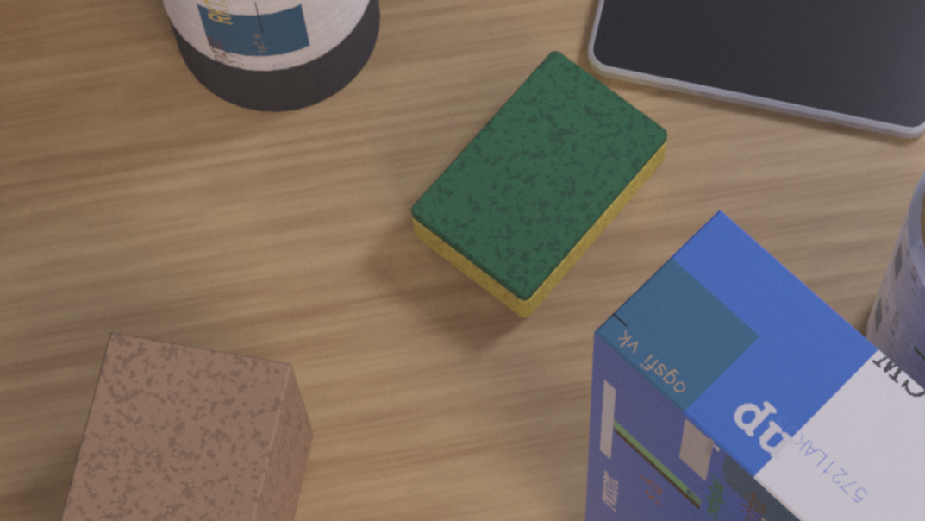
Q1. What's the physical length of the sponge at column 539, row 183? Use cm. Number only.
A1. 9.8

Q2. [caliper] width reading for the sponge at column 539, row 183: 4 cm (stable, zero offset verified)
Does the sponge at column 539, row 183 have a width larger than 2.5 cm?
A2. yes

